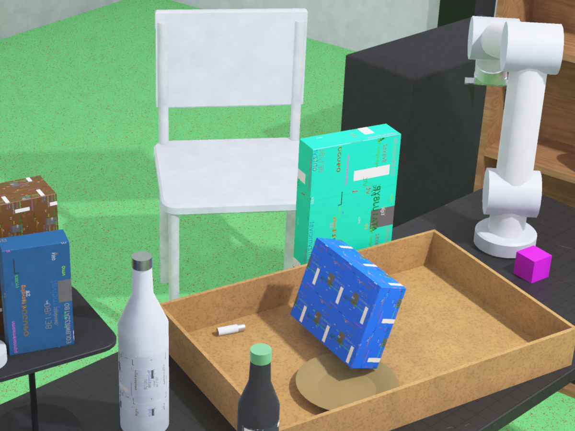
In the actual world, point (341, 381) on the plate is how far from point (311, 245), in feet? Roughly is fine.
About 1 foot.
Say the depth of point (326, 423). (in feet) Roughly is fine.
About 6 feet.
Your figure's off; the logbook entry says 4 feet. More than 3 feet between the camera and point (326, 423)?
Yes.
